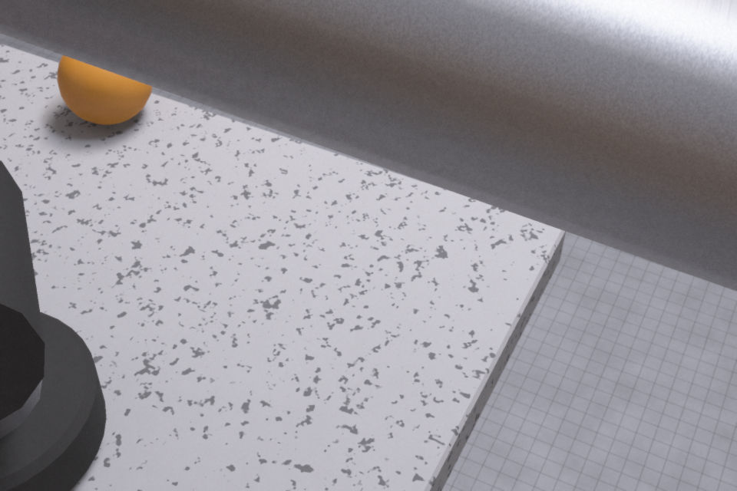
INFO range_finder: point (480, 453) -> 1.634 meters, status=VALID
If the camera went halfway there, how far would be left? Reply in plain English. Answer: That comes to 0.817 meters.
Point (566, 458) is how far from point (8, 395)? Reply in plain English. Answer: The Euclidean distance from point (8, 395) to point (566, 458) measures 1.25 meters.
